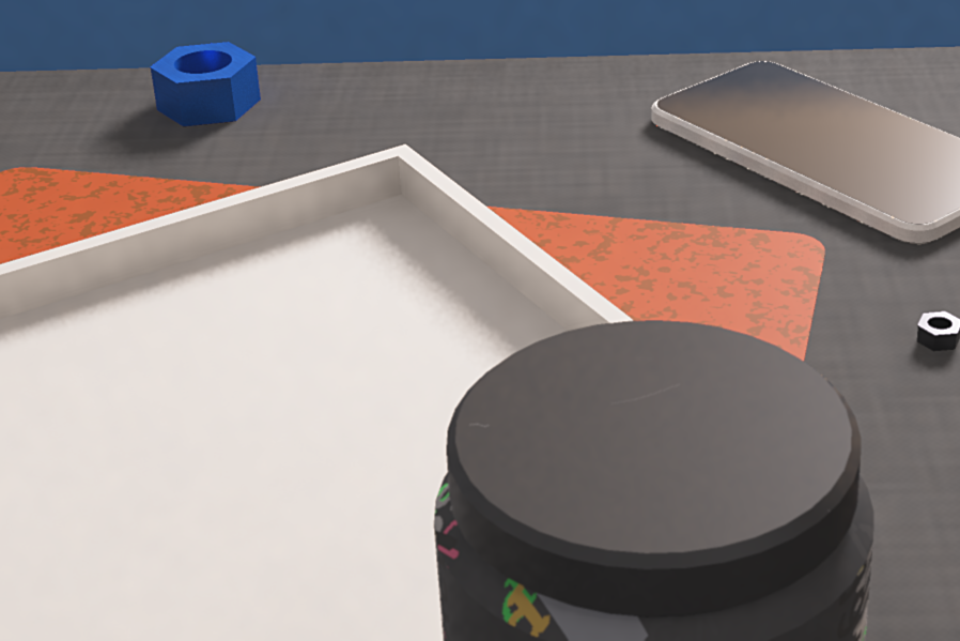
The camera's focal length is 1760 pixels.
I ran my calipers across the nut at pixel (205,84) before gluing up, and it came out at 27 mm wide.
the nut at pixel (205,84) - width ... 27 mm
